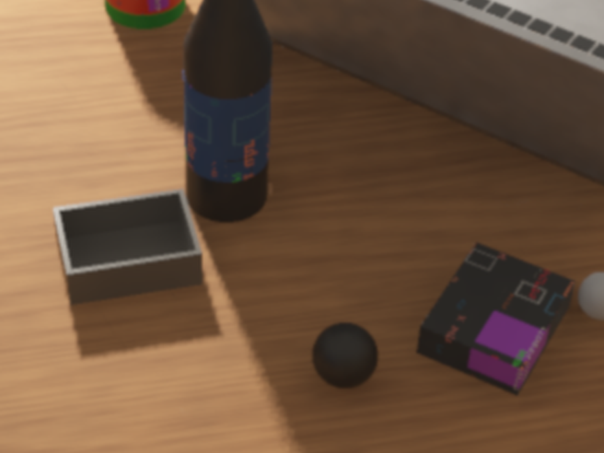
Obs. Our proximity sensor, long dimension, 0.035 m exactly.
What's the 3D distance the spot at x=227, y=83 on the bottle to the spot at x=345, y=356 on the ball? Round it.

A straight line from the spot at x=227, y=83 on the bottle to the spot at x=345, y=356 on the ball would be 0.2 m long.

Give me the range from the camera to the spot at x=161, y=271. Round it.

Seen from the camera, the spot at x=161, y=271 lies at a depth of 1.08 m.

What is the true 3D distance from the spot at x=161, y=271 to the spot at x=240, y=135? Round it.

The distance from the spot at x=161, y=271 to the spot at x=240, y=135 is 0.11 m.

